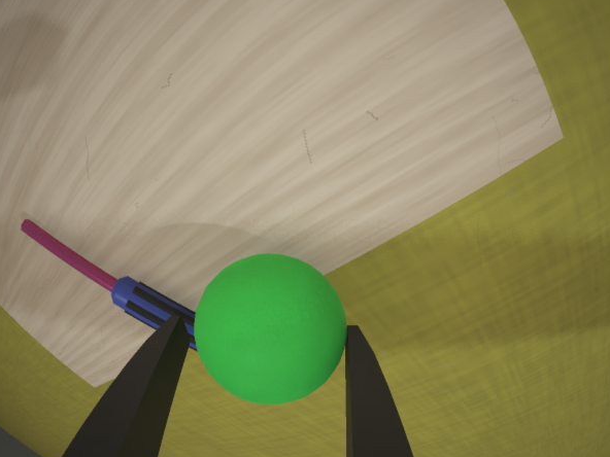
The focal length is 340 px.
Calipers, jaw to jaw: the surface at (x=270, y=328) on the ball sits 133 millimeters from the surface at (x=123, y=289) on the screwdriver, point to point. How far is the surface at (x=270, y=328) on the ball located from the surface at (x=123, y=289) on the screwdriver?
133 millimeters.
